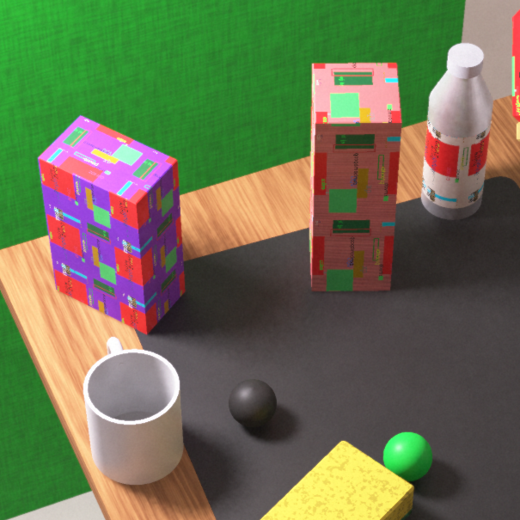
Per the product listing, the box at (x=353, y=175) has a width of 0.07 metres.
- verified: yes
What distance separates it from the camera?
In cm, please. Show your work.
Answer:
Actual span = 7.0 cm (from the question)
Edges: (310, 176), (397, 177)
Span in the image = √((397 - 310)² + (177 - 176)²) = 87 px
Focal length ≈ 1930 px
Distance = focal length · actual span / span in the image = 1930 · 7.0 / 87 = 155.3 cm
